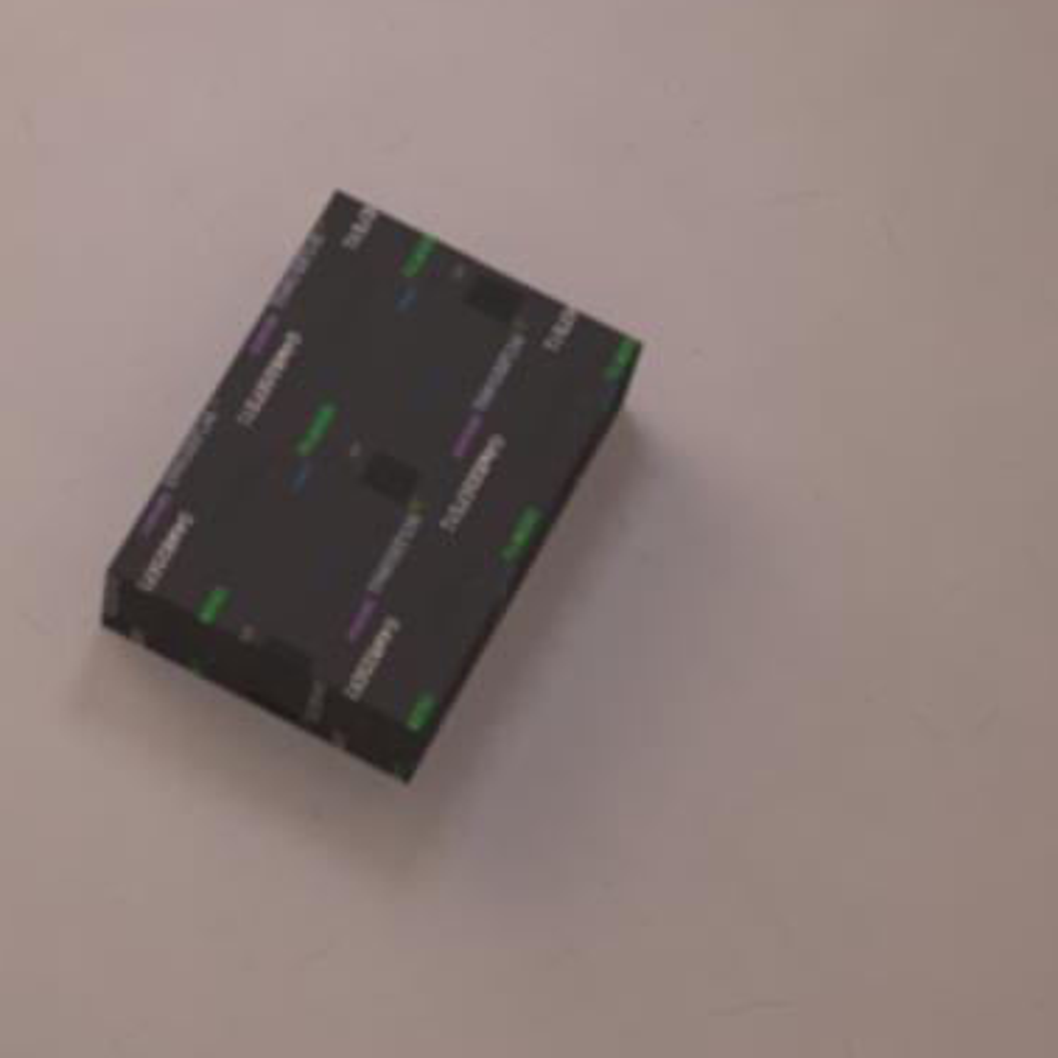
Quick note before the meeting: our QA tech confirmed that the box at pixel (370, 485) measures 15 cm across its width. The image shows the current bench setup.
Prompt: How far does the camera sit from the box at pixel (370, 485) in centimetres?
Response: 191

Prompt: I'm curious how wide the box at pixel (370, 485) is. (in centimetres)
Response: 15

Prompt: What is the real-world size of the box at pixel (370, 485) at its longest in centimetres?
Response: 21

